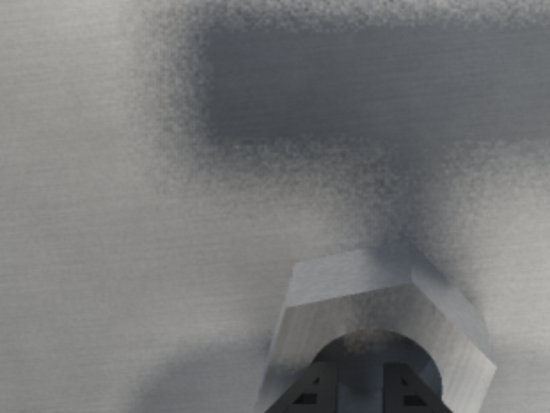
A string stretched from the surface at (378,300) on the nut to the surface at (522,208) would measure 1.4 in.
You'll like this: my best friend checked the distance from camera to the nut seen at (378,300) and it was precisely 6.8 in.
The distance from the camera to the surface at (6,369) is 8.3 in.
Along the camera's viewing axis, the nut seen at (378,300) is 6.8 in out.
